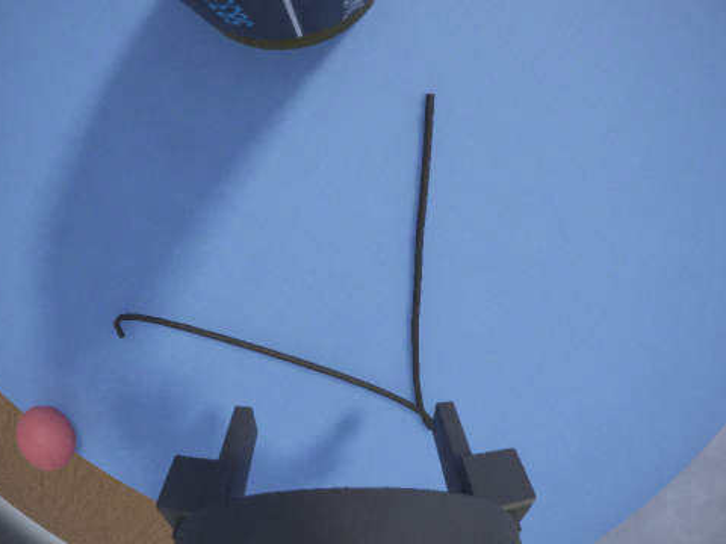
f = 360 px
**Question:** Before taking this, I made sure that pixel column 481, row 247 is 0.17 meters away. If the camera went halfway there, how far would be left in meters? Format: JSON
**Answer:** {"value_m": 0.085}

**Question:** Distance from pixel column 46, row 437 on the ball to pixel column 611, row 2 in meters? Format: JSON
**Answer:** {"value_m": 0.455}

